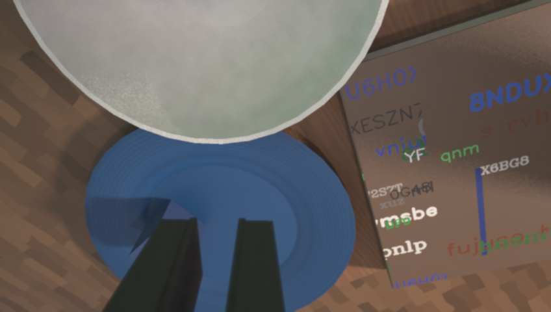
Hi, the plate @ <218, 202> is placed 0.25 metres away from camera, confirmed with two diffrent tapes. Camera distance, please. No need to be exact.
0.25 metres

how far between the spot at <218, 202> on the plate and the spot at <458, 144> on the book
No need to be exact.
approx. 0.16 metres

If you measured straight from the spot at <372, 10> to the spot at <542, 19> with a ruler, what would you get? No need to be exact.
approx. 0.09 metres

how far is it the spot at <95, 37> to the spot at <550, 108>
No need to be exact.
approx. 0.24 metres

